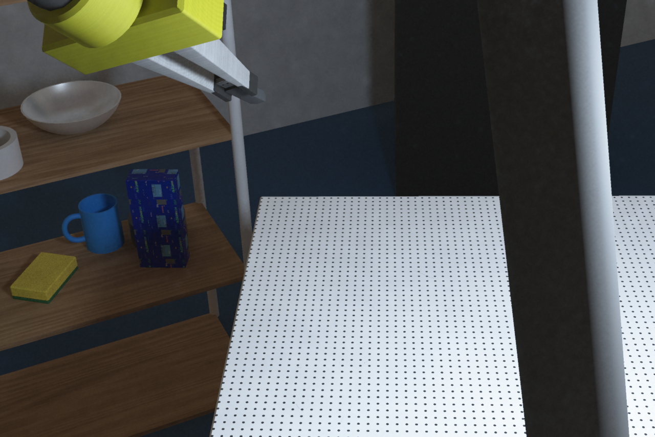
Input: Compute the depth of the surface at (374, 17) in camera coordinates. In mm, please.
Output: 2746 millimeters.
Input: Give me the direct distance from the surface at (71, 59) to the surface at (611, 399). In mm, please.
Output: 471 millimeters.
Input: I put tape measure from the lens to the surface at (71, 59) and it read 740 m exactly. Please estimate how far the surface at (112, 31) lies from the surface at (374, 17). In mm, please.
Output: 2142 millimeters.
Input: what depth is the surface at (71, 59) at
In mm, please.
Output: That 740 m doesn't fit this picture. I'd estimate 736 millimeters.
